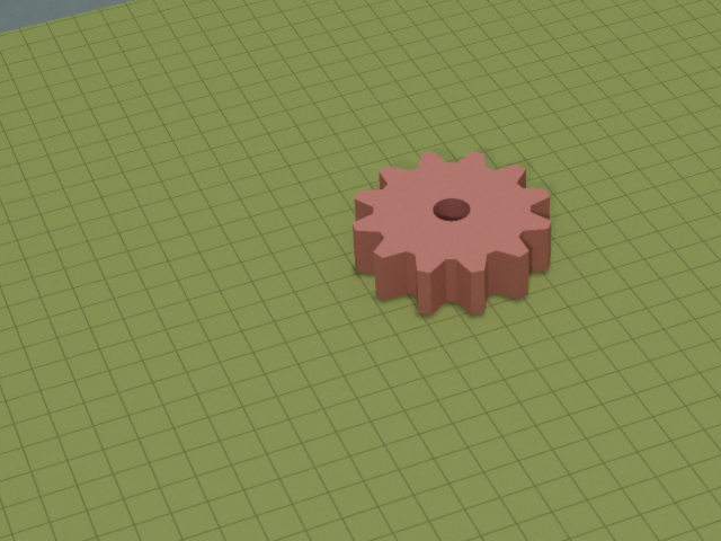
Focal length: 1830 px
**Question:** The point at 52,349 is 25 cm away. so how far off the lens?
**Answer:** 25 cm

